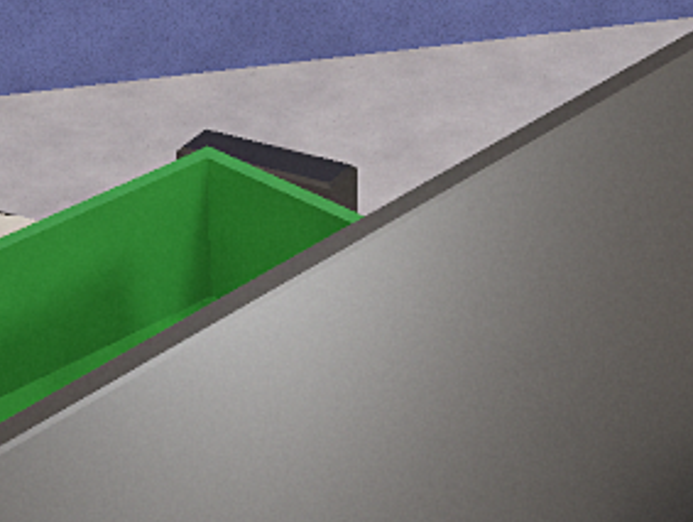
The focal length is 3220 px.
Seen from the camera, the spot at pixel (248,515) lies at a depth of 67.5 cm.
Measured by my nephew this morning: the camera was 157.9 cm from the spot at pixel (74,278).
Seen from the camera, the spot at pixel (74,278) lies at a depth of 157.9 cm.
